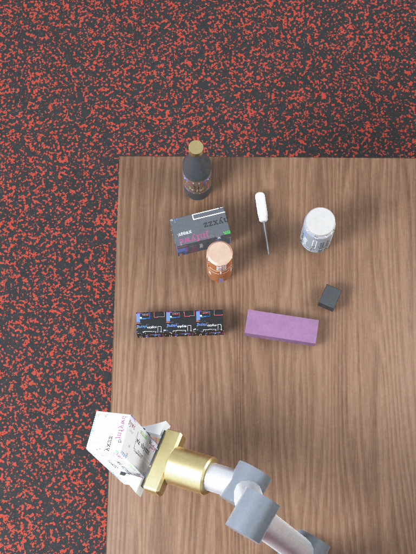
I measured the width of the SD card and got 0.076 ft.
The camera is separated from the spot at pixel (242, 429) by 7.4 ft.
